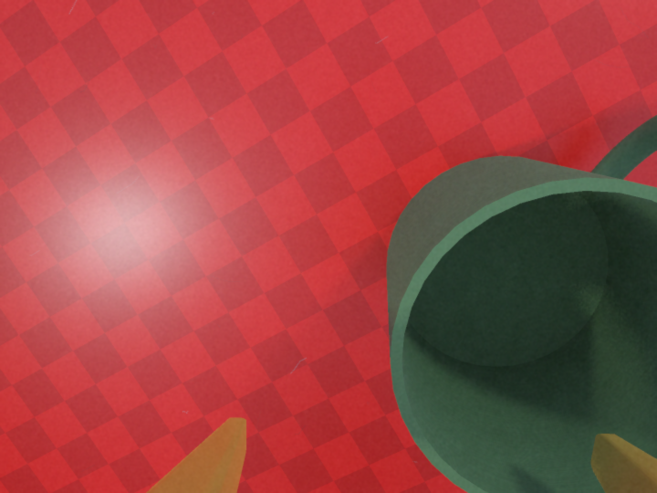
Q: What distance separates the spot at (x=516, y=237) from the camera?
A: 216 millimeters.
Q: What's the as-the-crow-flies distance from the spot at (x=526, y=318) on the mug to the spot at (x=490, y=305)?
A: 16 millimeters.
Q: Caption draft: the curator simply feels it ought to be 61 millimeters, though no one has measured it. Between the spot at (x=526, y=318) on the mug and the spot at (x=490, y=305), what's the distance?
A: 16 millimeters.
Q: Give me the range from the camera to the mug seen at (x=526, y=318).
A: 223 millimeters.
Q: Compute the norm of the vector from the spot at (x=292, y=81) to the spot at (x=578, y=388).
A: 157 millimeters.
